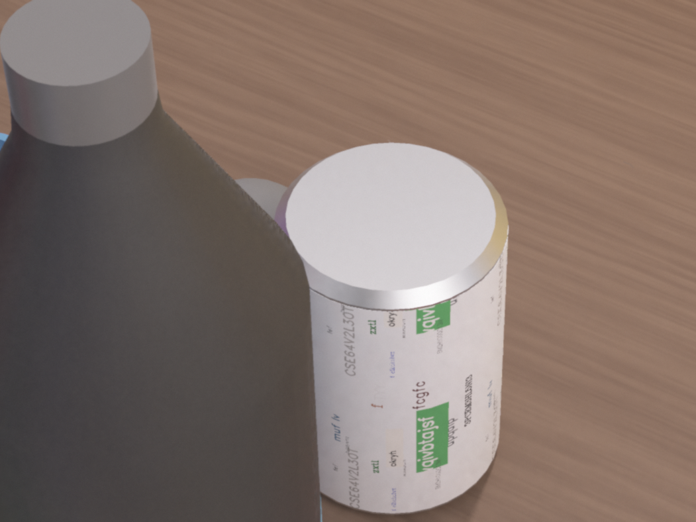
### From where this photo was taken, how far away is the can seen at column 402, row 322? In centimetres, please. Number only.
66

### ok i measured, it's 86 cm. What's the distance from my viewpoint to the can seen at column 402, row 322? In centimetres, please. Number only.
86

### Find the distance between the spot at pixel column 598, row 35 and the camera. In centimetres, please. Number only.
118

